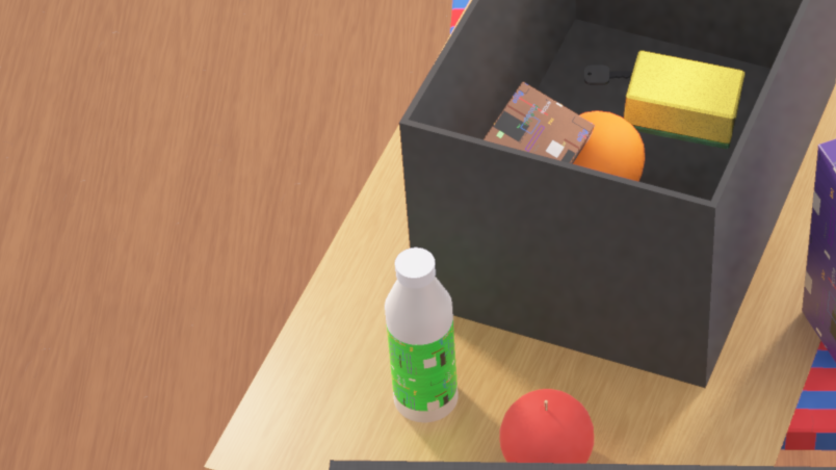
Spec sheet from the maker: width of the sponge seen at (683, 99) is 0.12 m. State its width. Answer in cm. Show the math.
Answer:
Actual size = 12.0 cm (as stated)
Answer: 12.0 cm
